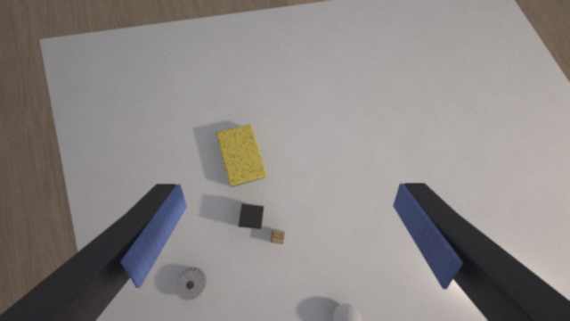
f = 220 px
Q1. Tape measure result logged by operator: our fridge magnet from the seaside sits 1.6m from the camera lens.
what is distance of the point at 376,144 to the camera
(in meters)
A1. ~0.459m

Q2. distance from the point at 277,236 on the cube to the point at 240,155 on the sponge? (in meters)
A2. ~0.146m

